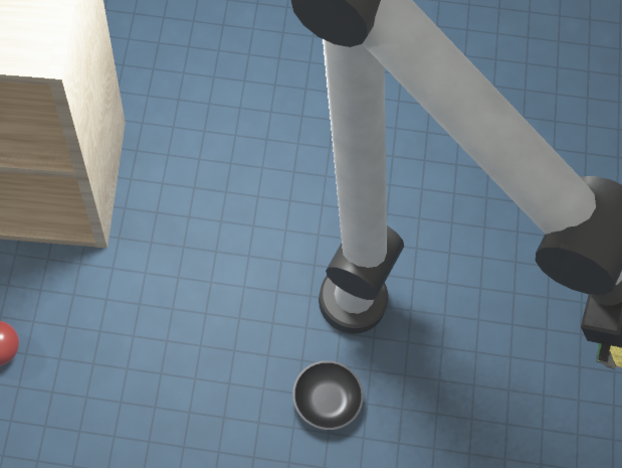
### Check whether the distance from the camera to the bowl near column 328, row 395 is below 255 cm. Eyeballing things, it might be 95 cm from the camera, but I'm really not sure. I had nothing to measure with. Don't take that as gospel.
yes

